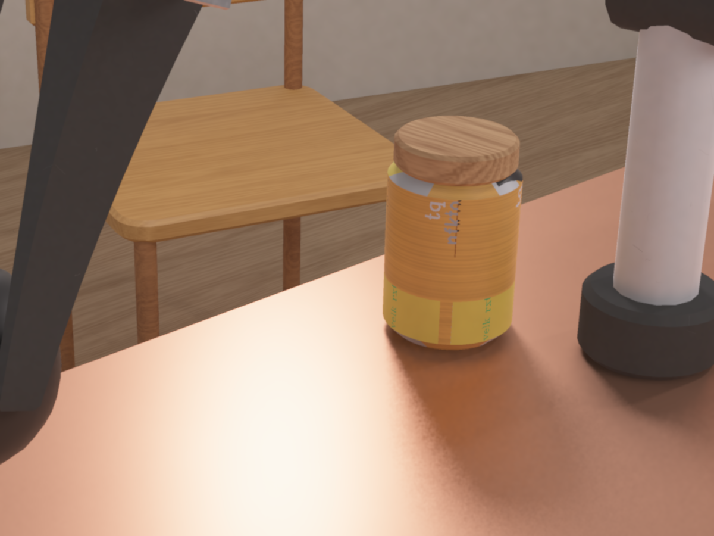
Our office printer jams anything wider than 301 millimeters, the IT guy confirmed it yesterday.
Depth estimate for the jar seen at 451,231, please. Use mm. 747 millimeters
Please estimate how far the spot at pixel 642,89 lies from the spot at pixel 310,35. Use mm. 2966 millimeters
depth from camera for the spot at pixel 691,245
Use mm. 743 millimeters
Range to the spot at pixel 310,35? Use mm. 3639 millimeters
